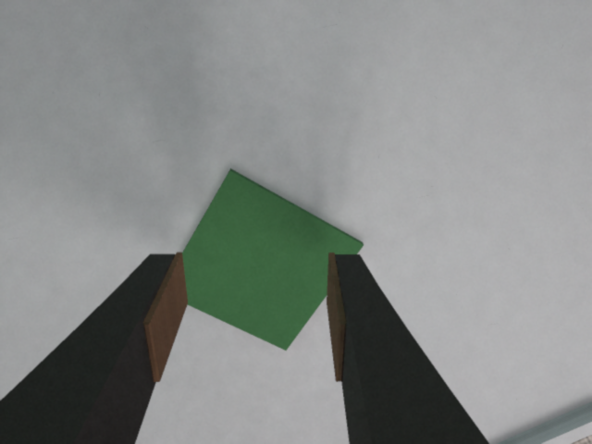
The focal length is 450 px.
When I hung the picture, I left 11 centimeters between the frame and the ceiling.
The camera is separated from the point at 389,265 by 16 centimeters.
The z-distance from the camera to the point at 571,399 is 18 centimeters.
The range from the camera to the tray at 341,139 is 14 centimeters.
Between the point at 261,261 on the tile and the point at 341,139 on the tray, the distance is 5 centimeters.
